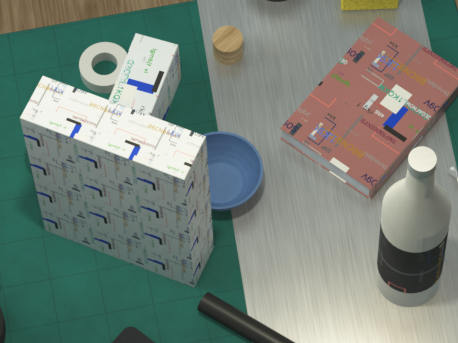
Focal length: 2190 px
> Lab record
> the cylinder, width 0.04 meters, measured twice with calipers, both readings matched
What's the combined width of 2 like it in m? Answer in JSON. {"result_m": 0.08}
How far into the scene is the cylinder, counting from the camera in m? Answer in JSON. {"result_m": 2.93}
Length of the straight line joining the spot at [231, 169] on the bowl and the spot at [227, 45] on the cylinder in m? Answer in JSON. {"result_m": 0.17}
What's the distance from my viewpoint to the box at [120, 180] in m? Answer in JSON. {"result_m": 2.61}
